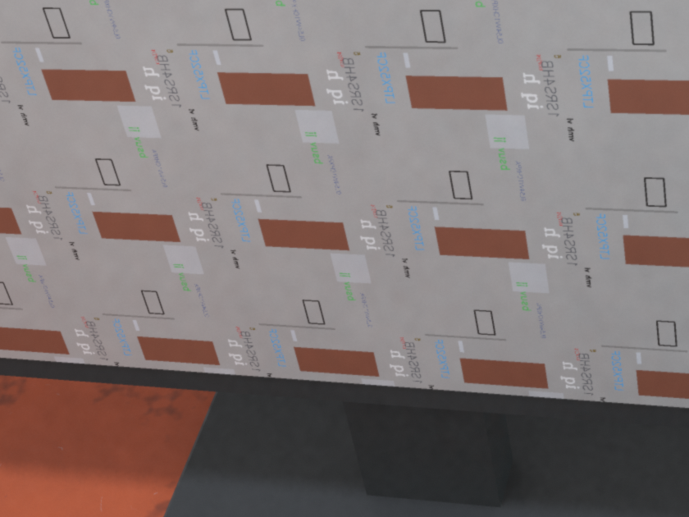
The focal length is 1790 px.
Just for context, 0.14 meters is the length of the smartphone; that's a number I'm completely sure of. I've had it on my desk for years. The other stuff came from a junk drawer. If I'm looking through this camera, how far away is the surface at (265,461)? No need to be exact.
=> 0.74 meters
